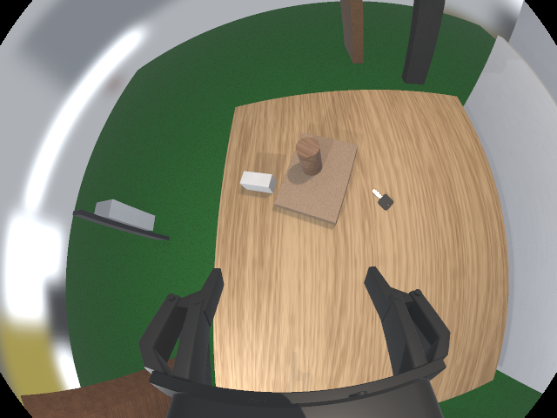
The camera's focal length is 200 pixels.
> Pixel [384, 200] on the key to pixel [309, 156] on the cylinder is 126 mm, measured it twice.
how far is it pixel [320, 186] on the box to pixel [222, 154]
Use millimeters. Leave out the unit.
1123
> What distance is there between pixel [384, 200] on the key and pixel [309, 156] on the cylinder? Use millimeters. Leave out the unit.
126
